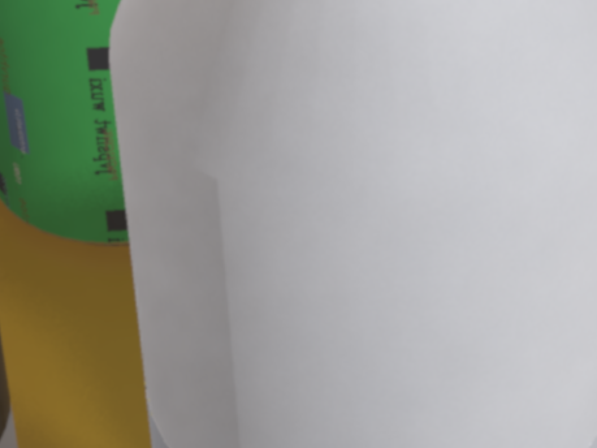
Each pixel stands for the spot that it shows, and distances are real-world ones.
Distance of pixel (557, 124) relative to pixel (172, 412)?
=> 9.7 centimeters
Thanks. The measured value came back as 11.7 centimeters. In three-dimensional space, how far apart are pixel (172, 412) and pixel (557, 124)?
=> 11.7 centimeters
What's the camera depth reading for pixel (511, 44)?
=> 58.7 centimeters
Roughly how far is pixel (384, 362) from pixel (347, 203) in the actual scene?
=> 4.3 centimeters
